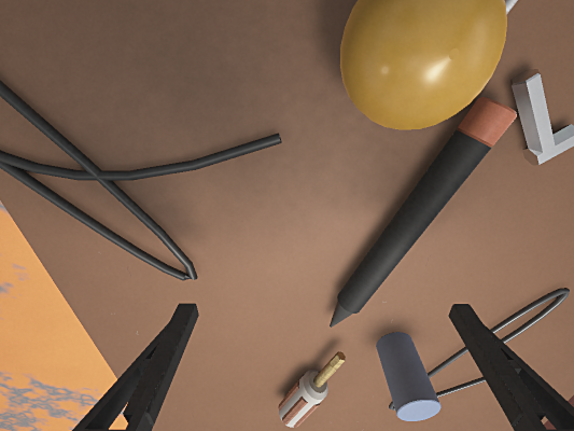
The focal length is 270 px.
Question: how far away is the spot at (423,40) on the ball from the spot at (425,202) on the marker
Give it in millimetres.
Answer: 72 mm

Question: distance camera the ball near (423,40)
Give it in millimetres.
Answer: 61 mm

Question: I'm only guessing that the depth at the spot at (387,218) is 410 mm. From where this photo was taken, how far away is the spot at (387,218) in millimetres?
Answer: 138 mm

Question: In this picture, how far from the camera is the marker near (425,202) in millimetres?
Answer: 117 mm

